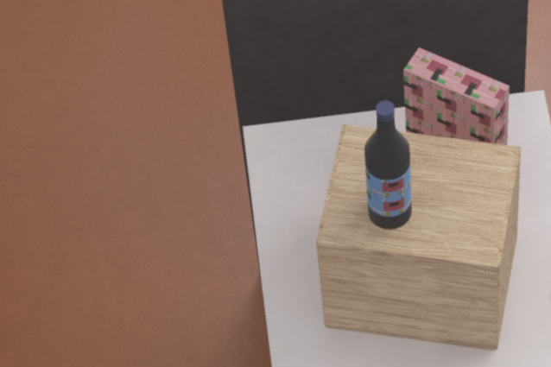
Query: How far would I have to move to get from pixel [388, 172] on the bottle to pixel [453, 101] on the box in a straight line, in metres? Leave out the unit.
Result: 0.38
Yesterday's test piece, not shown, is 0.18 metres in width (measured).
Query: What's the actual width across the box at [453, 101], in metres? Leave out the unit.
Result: 0.2
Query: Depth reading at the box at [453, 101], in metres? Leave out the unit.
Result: 4.16
